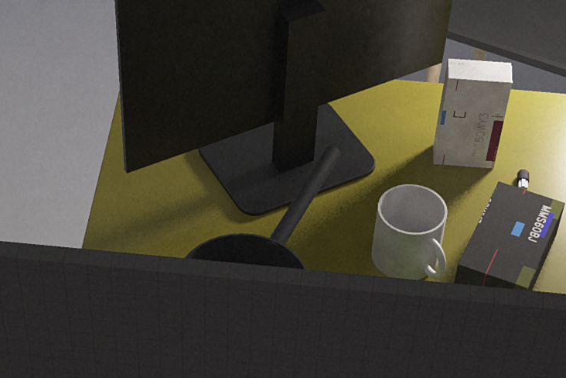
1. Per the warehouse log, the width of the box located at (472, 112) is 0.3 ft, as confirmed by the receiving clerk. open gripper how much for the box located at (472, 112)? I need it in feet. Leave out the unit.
0.3
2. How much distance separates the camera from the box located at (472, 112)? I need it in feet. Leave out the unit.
6.6
